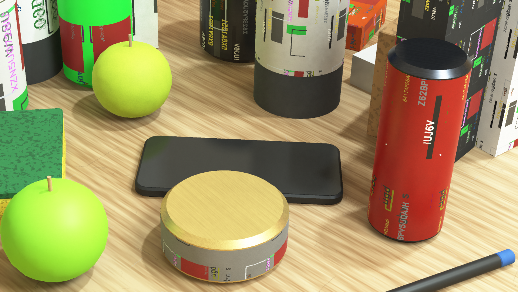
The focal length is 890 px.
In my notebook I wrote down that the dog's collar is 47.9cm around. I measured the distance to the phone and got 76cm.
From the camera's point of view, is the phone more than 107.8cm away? No.
